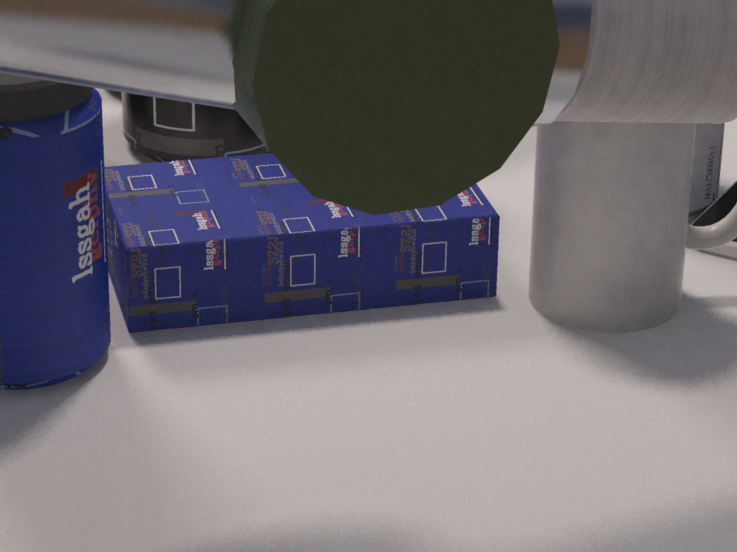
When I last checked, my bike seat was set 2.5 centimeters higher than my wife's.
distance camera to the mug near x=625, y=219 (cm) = 95
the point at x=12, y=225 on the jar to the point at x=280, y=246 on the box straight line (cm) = 12.8
